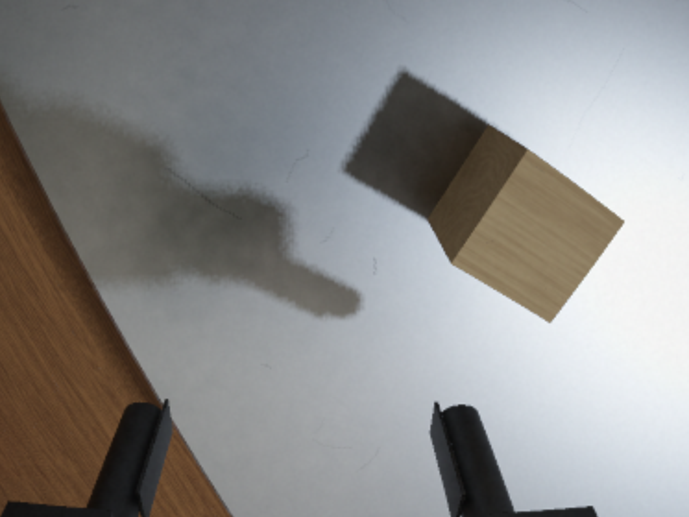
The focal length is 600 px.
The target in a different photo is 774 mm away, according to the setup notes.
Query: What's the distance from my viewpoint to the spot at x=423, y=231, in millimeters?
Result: 151 mm
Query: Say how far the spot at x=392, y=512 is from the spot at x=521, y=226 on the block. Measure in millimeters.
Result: 116 mm
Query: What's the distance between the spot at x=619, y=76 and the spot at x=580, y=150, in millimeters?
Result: 22 mm
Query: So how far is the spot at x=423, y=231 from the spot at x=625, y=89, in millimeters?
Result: 65 mm
